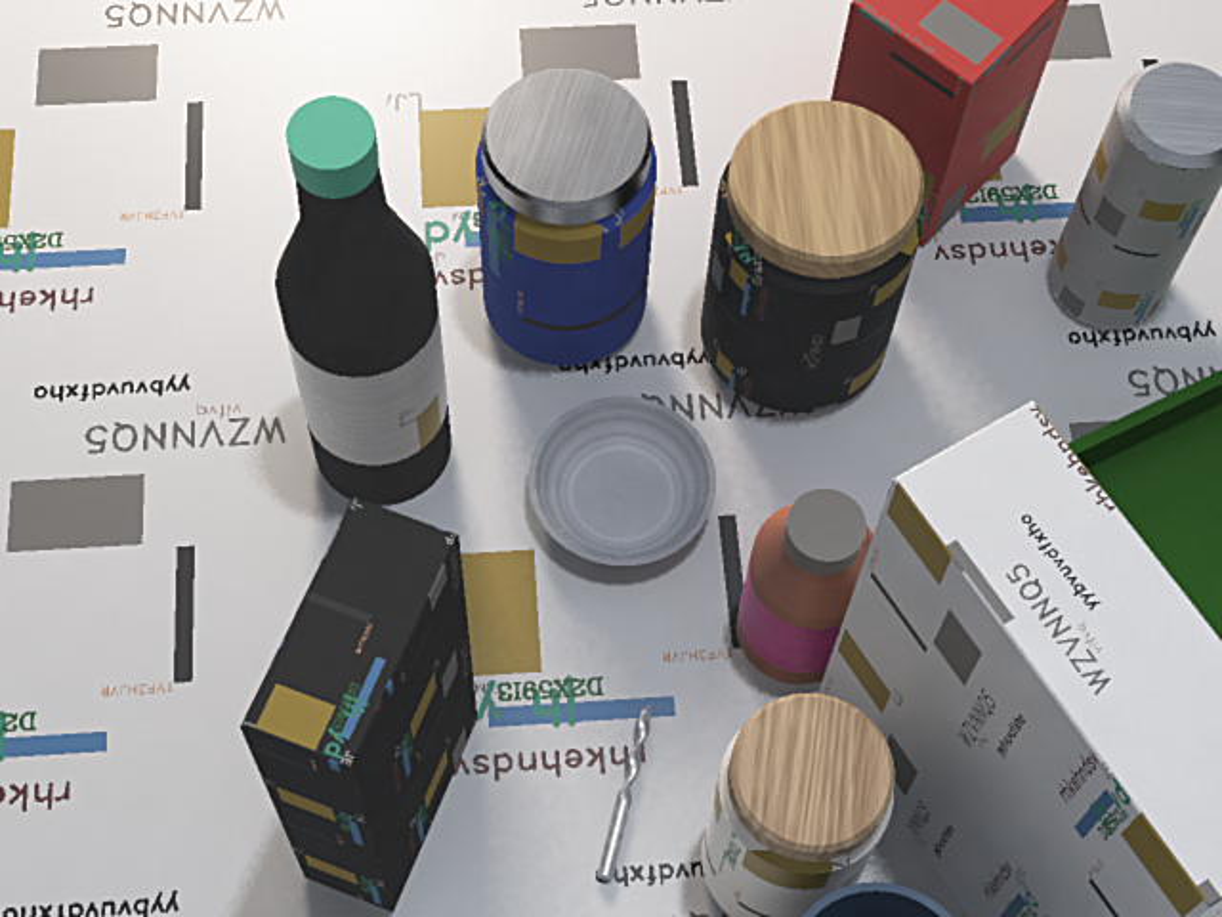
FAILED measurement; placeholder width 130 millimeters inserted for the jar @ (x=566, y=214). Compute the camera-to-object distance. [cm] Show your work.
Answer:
Real span: about 7.0 cm
Opposite edges: (480, 216), (652, 216)
Span in pixels = 652 - 480 = 172 px
Focal length: about 2000 px
Depth = focal length * real span / span in pixels = 2000 * 7.0 / 172 = 81.4 cm
